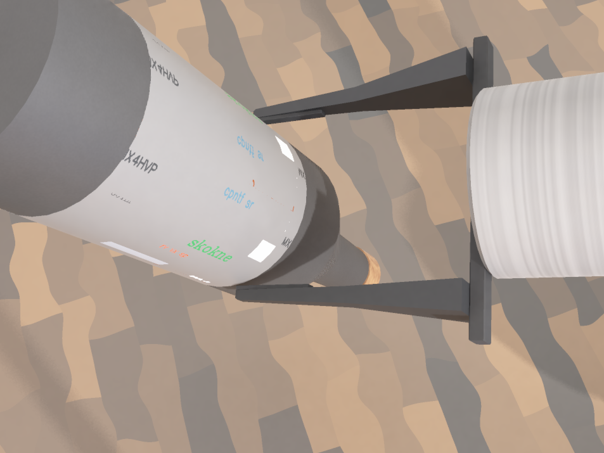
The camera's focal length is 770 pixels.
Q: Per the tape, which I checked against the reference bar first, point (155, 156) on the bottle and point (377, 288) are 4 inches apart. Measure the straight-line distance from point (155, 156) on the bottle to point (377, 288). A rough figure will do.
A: 4 inches
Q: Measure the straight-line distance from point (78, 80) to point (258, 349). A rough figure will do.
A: 14 inches
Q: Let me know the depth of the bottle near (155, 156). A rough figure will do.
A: 9 inches
